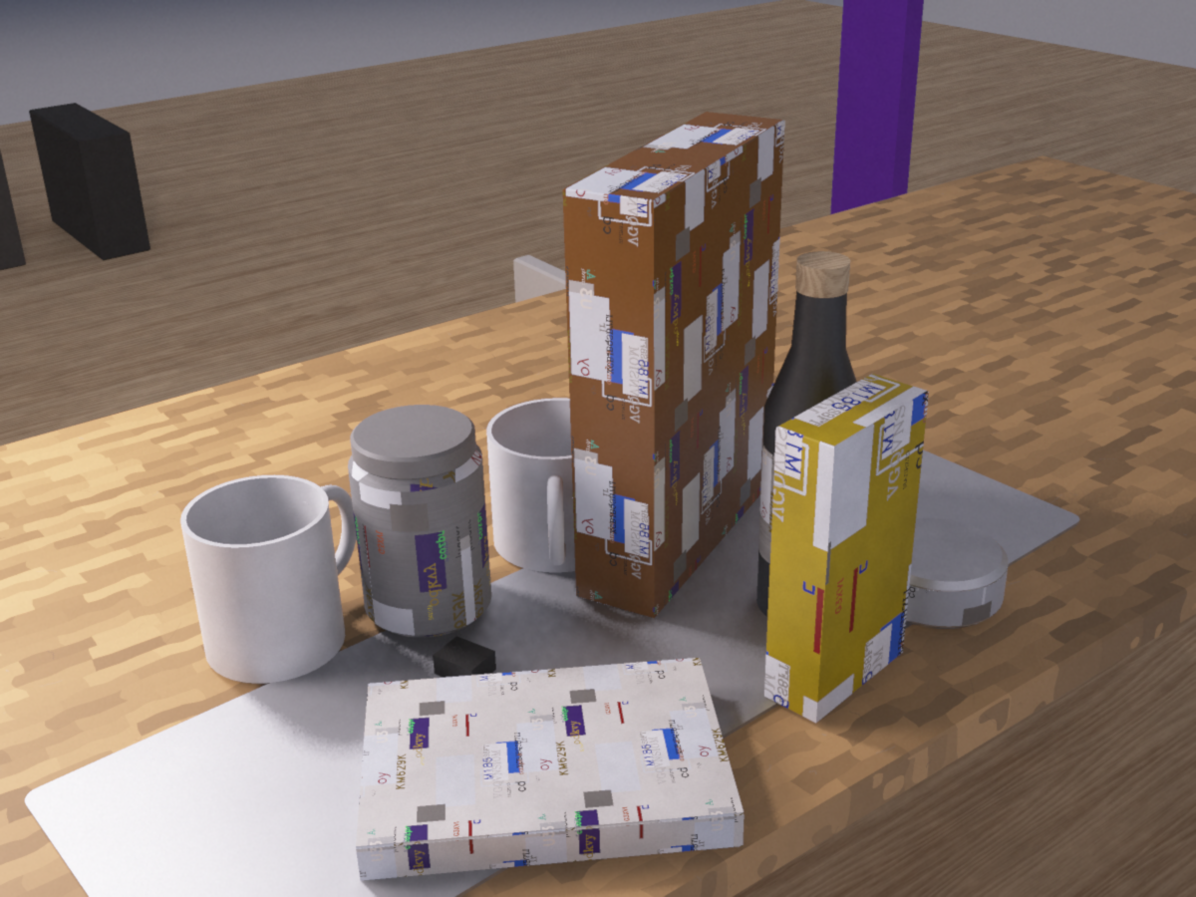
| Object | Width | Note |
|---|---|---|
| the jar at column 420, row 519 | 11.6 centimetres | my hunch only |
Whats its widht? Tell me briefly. 7.9 centimetres or so.
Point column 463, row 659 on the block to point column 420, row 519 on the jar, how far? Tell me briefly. 8.7 centimetres
